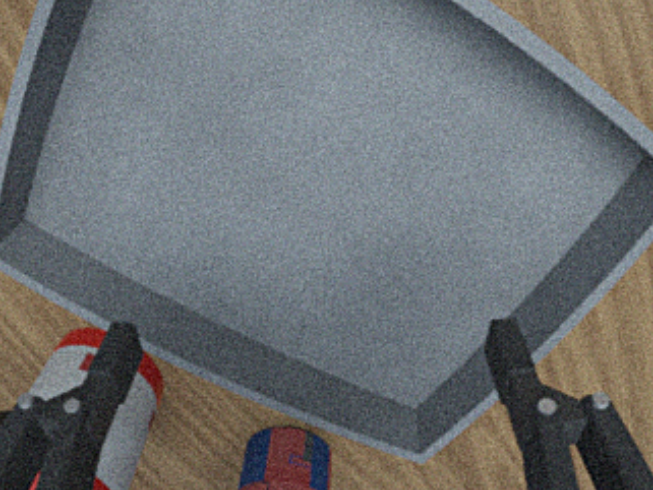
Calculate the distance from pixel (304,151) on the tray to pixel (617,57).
0.134 m
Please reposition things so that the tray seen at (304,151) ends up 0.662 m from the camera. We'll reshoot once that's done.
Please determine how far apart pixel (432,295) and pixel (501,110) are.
0.091 m
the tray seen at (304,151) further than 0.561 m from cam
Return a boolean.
false
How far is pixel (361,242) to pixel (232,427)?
0.154 m
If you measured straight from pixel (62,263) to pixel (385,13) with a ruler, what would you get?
0.179 m
